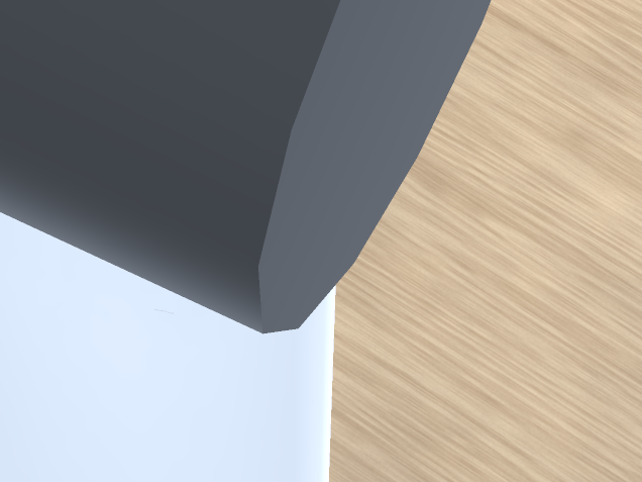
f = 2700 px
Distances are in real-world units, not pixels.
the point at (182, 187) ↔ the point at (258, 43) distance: 0.7 inches.
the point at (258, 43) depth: 9.1 inches.
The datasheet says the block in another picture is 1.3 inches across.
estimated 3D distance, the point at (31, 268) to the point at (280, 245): 2.3 inches.
